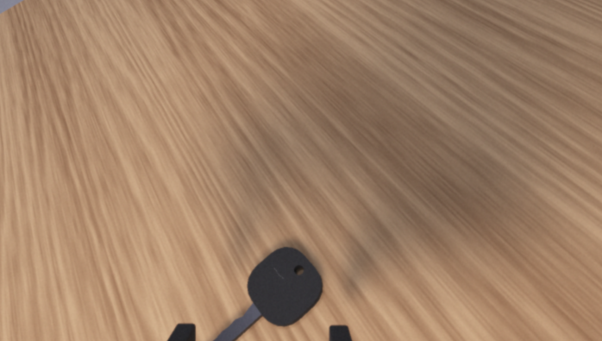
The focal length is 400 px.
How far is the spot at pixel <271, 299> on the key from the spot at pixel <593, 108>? approx 6 inches
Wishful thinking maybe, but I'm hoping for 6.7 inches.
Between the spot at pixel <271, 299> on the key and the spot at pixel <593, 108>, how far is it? Looks like 6 inches.
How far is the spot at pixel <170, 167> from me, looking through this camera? 8.2 inches.
